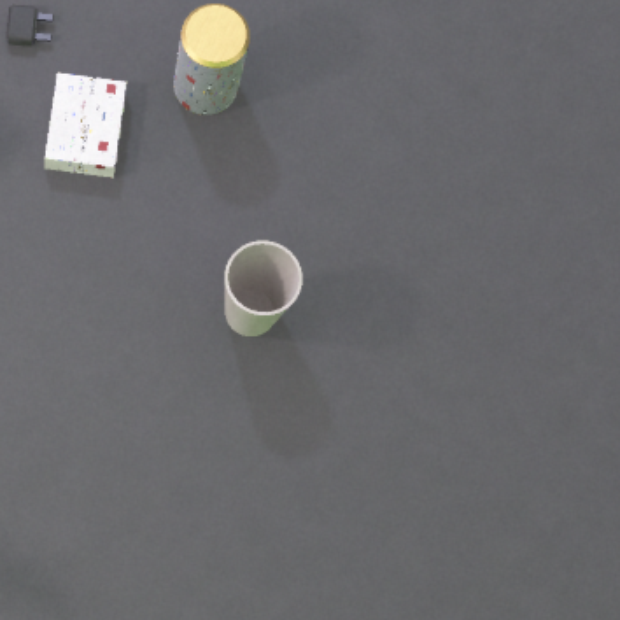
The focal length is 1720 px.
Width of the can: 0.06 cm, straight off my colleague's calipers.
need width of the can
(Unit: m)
It looks closer to 0.06 m, so I'd double-check that 0.06 cm.
